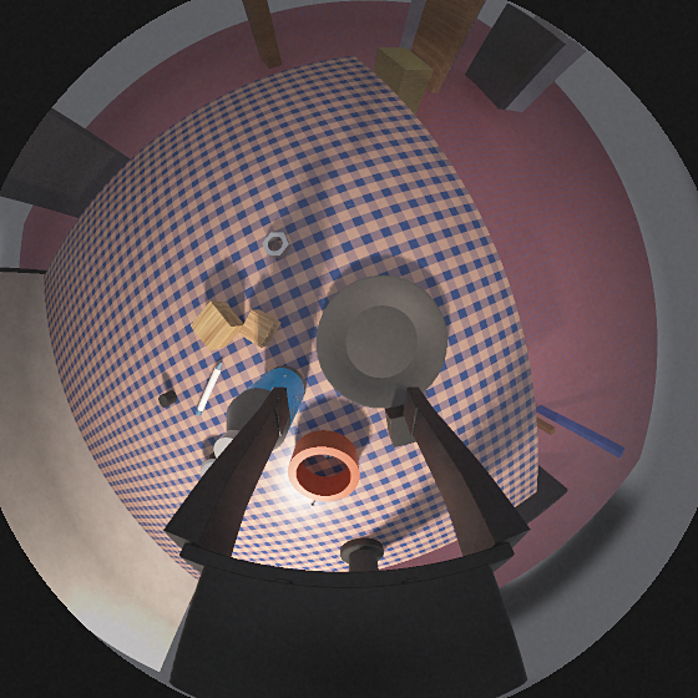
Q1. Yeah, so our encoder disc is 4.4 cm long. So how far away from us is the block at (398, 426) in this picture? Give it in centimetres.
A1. 29.3 cm

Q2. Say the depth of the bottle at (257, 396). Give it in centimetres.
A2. 19.3 cm

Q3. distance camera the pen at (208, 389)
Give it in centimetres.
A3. 31 cm

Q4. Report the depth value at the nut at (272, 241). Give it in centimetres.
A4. 28.9 cm

